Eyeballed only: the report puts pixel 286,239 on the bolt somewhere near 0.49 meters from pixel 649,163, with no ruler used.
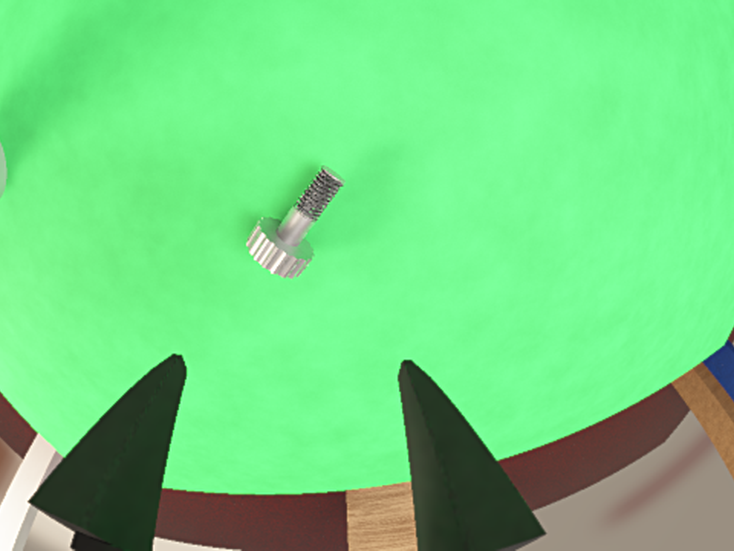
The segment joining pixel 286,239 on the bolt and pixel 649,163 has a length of 0.38 meters.
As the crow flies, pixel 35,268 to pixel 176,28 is 0.3 meters.
